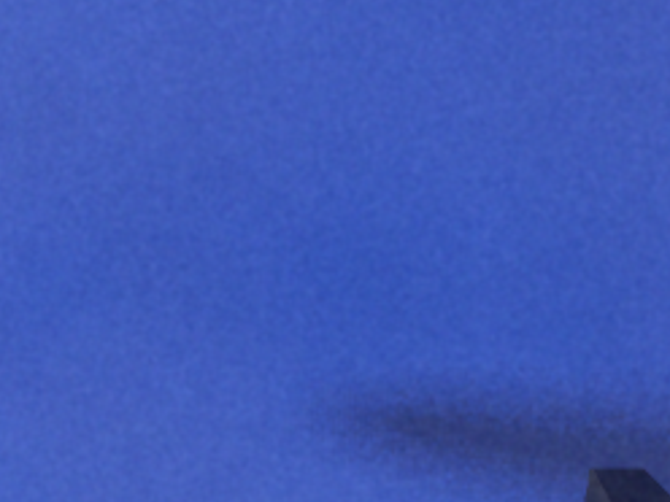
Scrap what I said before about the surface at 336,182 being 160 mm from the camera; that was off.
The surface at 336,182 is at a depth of 141 mm.
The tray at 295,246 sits 143 mm from the camera.
